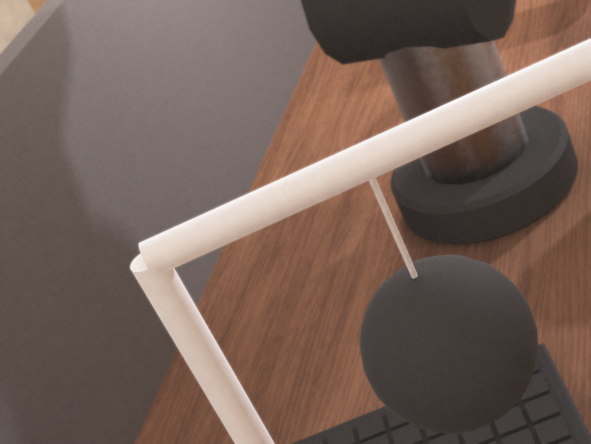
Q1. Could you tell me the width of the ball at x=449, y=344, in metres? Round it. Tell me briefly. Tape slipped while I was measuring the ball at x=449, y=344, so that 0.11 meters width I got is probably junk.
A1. roughly 0.06 meters

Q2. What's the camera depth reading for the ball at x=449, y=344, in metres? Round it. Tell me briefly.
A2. Somewhere near 0.34 meters.

